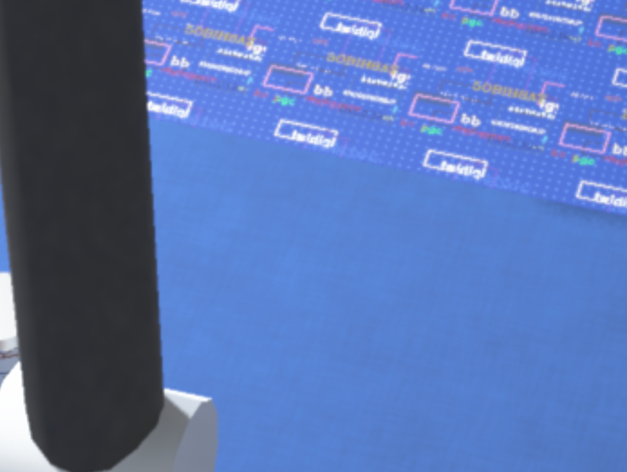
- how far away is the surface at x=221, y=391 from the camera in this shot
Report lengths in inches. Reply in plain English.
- That's 58.3 in.
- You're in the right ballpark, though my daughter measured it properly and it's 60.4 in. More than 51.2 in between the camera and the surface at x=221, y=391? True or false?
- True
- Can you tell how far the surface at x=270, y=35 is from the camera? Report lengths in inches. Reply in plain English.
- Depth: 107.7 in.
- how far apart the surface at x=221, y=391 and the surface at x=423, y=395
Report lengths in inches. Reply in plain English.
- 4.8 in
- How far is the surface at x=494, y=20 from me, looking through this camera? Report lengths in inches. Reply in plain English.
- 107.6 in.
